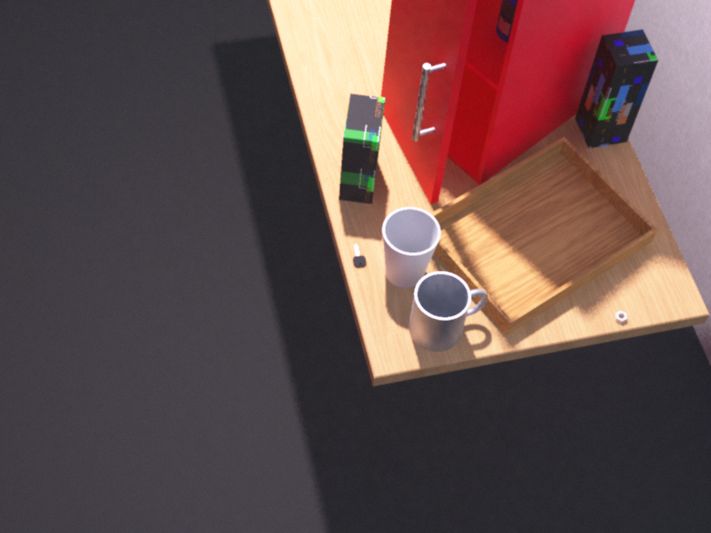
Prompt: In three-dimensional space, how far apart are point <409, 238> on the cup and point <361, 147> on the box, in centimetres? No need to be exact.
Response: about 16 cm

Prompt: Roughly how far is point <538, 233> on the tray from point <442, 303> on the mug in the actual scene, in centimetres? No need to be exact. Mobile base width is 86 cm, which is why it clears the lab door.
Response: about 22 cm

